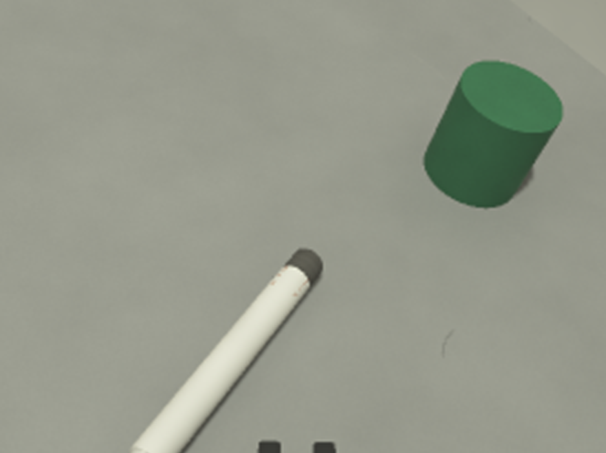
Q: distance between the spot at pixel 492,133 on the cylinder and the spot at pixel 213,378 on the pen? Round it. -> Roughly 0.11 m
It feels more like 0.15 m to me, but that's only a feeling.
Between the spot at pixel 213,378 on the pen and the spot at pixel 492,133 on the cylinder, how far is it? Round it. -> Roughly 0.11 m
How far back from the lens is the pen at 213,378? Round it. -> Roughly 0.18 m
